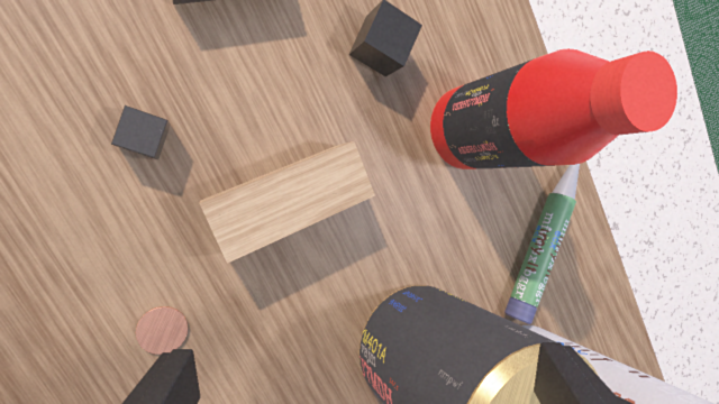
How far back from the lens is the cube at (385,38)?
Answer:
22.6 cm
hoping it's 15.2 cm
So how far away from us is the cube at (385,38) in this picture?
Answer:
22.6 cm
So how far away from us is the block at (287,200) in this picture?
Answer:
20.7 cm
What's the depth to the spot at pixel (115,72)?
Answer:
20.6 cm
